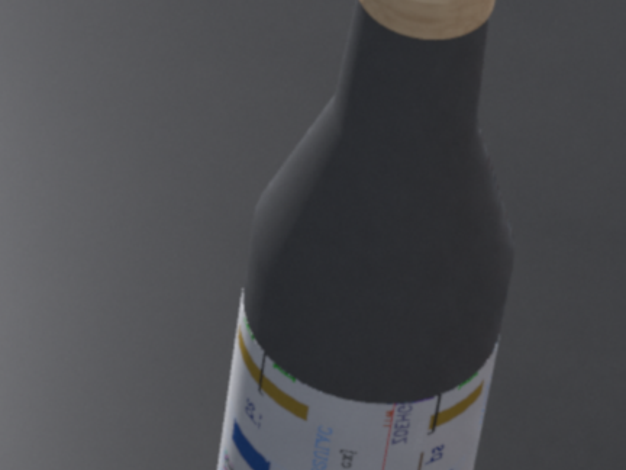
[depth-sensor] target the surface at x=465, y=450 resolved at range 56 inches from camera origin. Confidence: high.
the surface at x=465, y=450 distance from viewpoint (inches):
56
